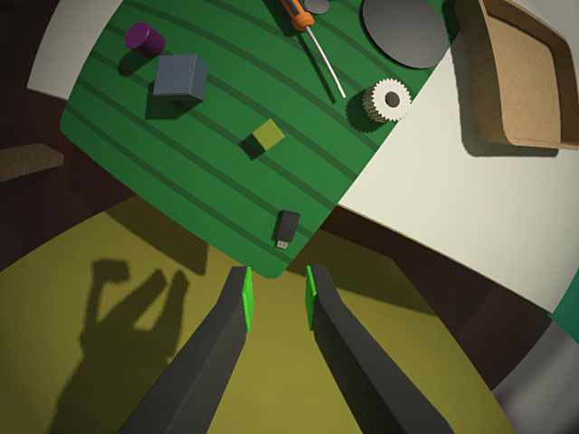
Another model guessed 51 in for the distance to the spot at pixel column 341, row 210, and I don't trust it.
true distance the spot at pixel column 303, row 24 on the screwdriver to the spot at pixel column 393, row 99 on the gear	3 in
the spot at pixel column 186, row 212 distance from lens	8 in
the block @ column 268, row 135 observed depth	6 in
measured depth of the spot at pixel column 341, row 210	43 in
